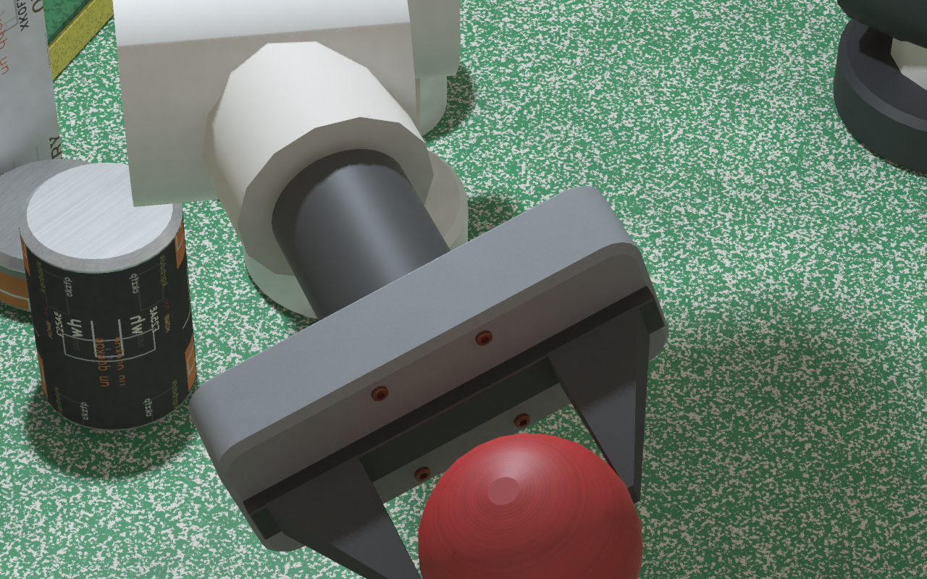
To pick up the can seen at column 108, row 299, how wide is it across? 7.3 cm
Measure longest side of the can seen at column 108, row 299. 12.6 cm
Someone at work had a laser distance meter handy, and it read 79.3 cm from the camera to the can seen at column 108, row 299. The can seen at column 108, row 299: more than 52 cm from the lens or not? yes
